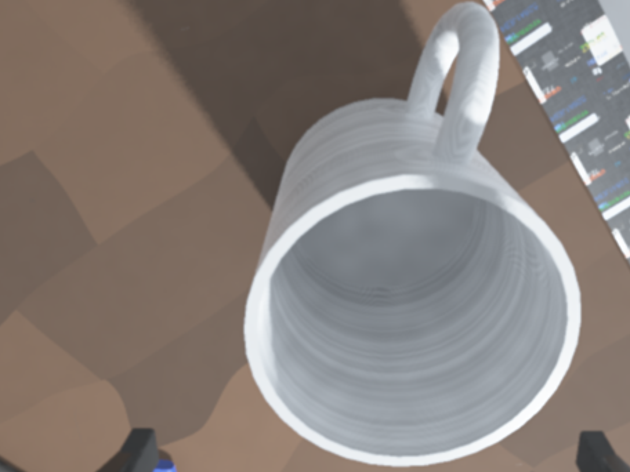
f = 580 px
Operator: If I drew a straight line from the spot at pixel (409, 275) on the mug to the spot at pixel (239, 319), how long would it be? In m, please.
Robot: approximately 0.077 m
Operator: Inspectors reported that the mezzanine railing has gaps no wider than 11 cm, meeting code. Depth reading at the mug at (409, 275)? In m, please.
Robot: approximately 0.242 m
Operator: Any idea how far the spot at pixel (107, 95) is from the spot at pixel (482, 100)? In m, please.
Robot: approximately 0.148 m
